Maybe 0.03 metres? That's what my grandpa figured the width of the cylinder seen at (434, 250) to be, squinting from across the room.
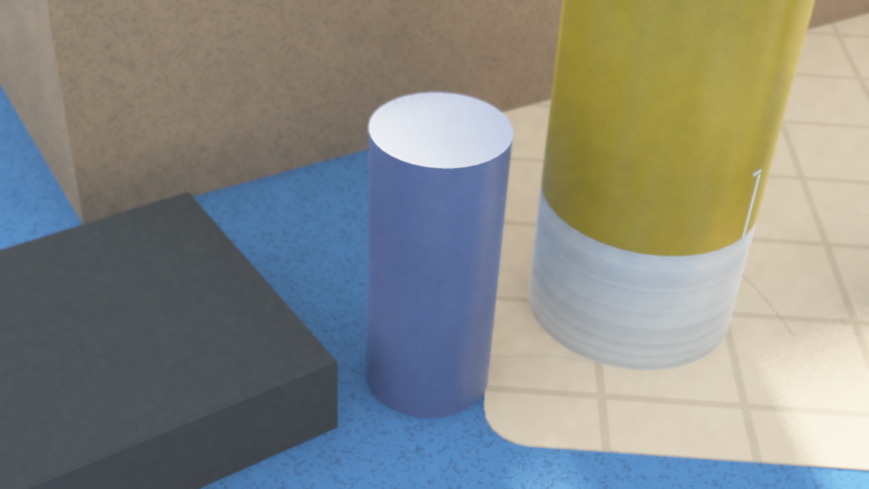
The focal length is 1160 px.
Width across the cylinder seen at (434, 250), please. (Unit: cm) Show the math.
Distance from the camera ≈ 28.4 cm
Opposite edges: (367, 252), (500, 258)
Span in the image = √((500 − 367)² + (258 − 252)²) = 133 px
Actual span = distance from the camera × span in the image ÷ focal length = 28.4 × 133 ÷ 1160 = 3.3 cm
